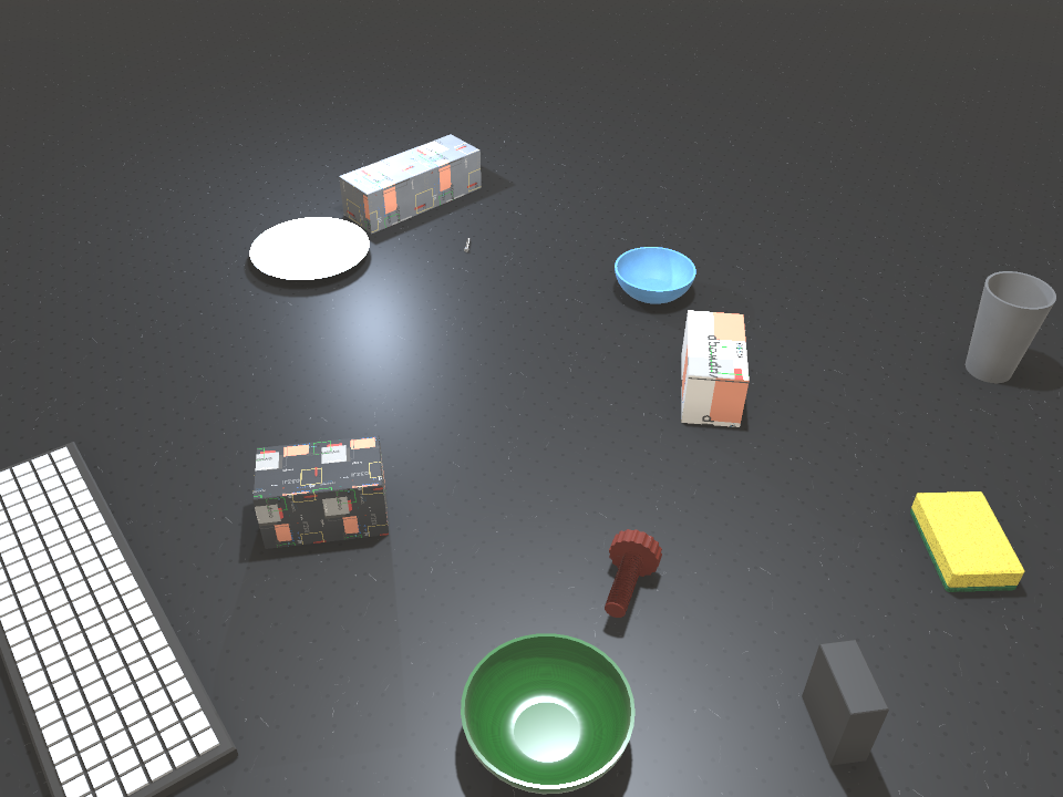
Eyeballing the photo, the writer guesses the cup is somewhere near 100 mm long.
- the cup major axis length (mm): 127
